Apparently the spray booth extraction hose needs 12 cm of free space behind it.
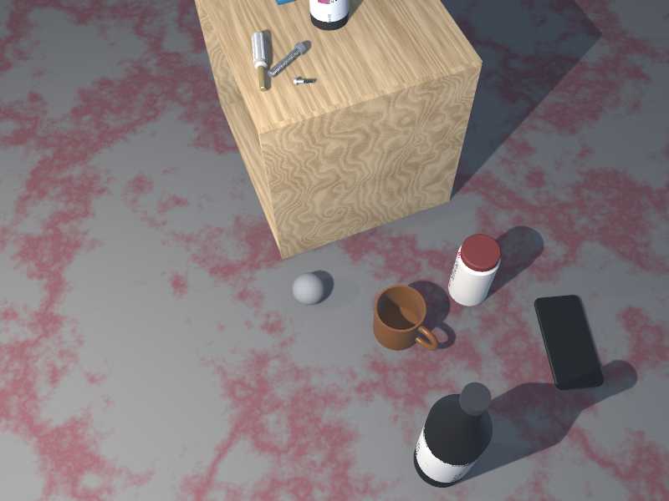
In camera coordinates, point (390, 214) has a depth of 110.1 cm.
